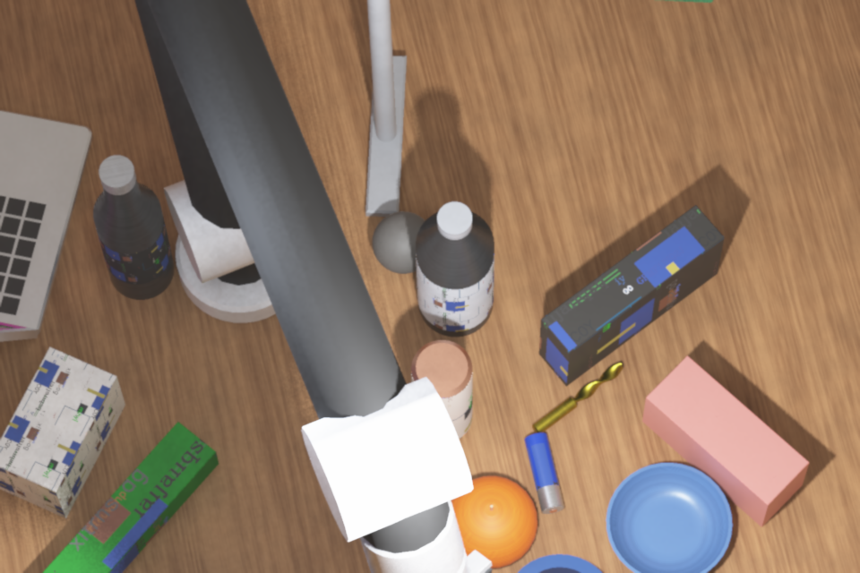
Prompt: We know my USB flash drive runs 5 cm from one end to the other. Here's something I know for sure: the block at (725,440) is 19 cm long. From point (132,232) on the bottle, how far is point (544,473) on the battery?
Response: approx. 52 cm

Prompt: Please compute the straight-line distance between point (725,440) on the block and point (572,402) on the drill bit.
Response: approx. 19 cm

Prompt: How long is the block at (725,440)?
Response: 19 cm

